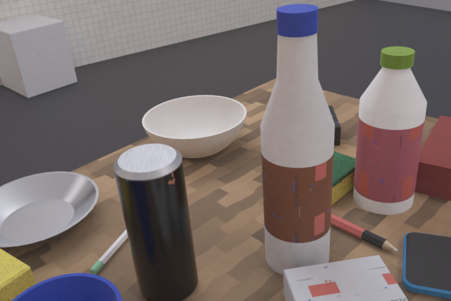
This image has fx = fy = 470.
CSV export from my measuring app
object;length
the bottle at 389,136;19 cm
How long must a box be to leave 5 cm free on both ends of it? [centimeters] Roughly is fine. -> 29 cm
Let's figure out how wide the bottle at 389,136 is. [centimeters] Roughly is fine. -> 7 cm
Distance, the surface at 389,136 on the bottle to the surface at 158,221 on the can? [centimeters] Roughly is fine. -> 26 cm
